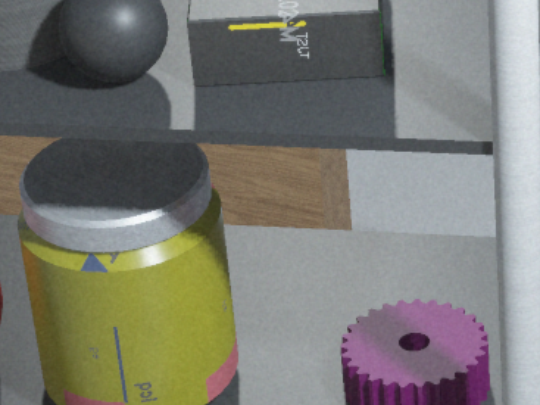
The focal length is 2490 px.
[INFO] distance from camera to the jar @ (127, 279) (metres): 0.96
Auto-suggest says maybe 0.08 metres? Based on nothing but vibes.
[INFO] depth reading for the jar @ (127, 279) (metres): 0.96
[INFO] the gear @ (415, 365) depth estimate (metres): 0.98
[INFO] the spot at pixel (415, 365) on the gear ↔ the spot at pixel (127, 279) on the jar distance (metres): 0.12
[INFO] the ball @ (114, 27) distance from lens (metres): 0.9
